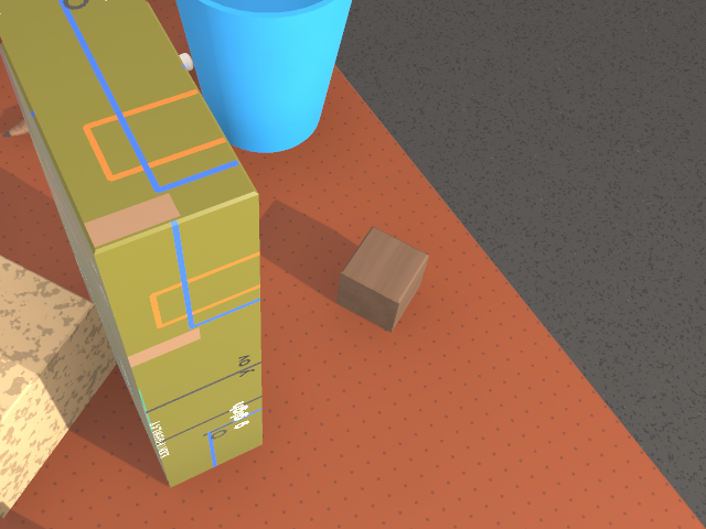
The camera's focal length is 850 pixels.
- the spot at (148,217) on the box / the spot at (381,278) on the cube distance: 18.7 cm
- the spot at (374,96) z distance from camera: 137.8 cm
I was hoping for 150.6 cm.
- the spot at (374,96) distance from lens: 137.8 cm
